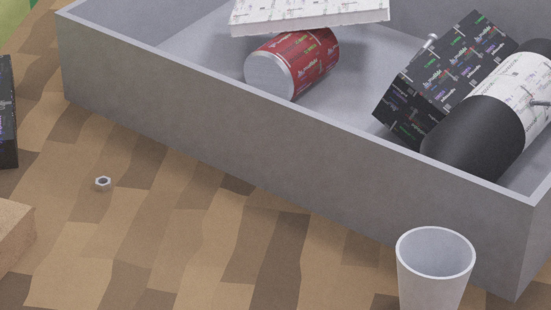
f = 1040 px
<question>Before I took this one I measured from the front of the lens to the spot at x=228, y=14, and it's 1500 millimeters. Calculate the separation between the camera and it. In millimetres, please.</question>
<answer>1500 millimeters</answer>
